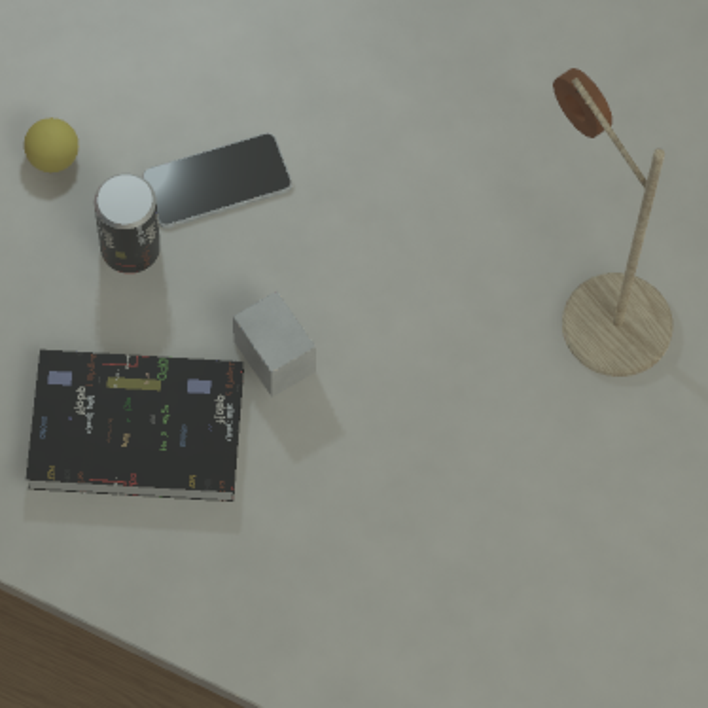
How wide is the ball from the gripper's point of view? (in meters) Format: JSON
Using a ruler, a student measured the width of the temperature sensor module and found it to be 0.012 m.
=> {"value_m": 0.06}
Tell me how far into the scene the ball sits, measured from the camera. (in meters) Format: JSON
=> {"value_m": 3.29}
